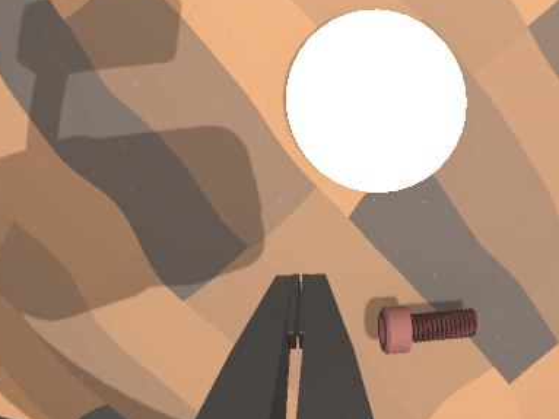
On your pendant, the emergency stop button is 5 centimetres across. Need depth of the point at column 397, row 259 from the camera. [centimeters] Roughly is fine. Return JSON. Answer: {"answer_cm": 21}
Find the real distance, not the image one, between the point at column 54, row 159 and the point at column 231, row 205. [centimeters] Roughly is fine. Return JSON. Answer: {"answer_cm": 10}
